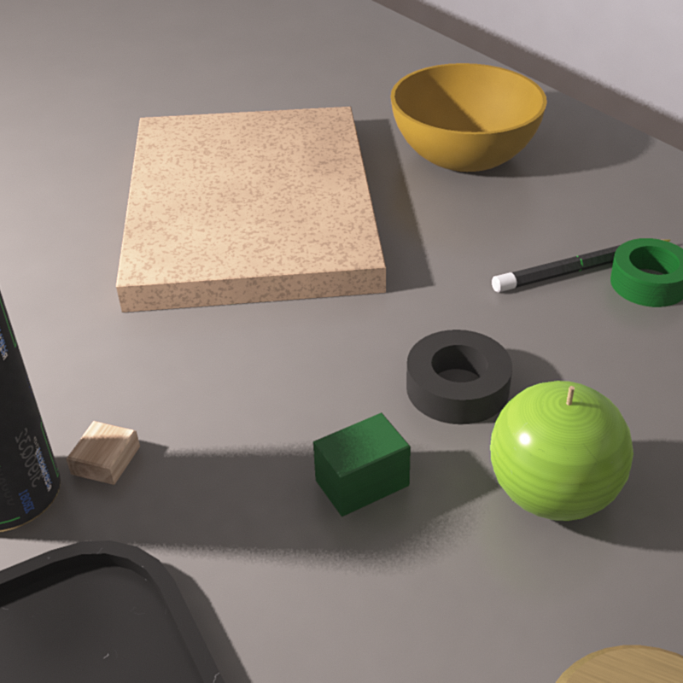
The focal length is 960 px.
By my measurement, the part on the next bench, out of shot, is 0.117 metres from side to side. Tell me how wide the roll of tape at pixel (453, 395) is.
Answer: about 0.058 metres
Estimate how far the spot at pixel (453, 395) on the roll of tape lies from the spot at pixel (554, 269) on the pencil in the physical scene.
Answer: about 0.151 metres
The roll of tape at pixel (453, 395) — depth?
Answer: about 0.521 metres
